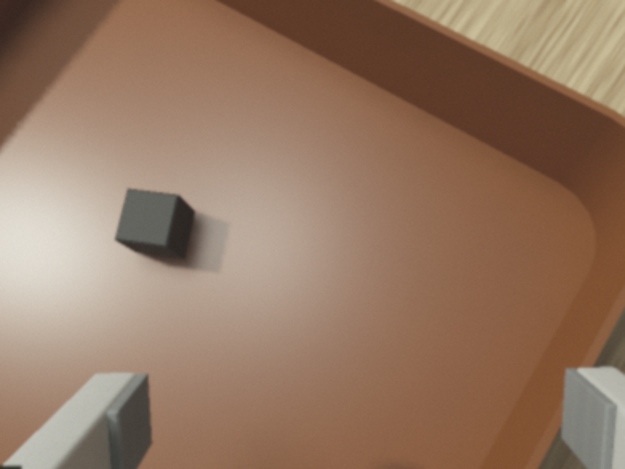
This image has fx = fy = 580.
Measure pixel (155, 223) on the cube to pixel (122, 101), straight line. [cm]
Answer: 7.1 centimetres
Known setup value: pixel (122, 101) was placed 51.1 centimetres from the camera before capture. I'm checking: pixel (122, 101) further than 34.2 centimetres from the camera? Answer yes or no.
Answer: yes
